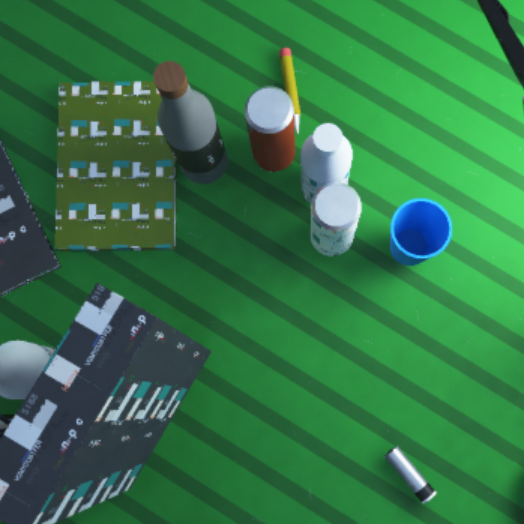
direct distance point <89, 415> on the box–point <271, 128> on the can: 37.9 centimeters.
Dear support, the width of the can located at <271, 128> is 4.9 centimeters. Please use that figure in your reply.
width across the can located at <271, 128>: 4.9 centimeters.
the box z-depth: 54.8 centimeters.
